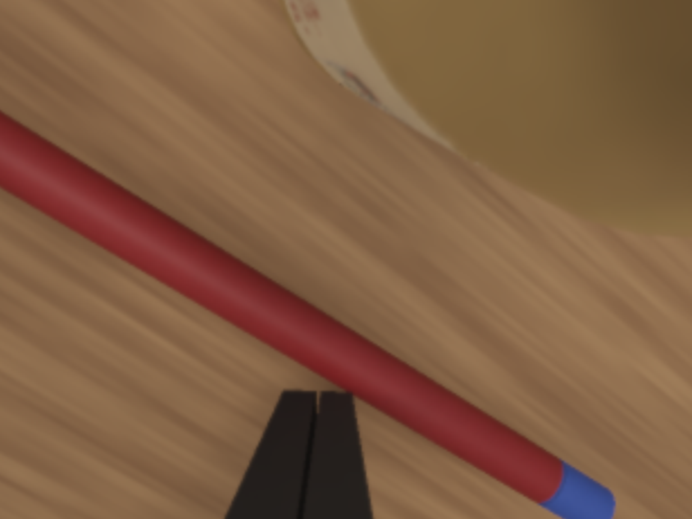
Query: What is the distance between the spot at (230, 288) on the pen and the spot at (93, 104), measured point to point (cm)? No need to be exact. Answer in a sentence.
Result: The spot at (230, 288) on the pen and the spot at (93, 104) are 3 centimetres apart.
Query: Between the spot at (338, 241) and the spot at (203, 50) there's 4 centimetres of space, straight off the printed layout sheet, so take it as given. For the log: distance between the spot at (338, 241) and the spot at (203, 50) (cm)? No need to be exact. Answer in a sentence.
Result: Measured in 3D, the distance from the spot at (338, 241) to the spot at (203, 50) is 4 centimetres.
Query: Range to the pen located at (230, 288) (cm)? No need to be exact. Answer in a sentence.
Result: Seen from the camera, the pen located at (230, 288) lies at a depth of 13 centimetres.
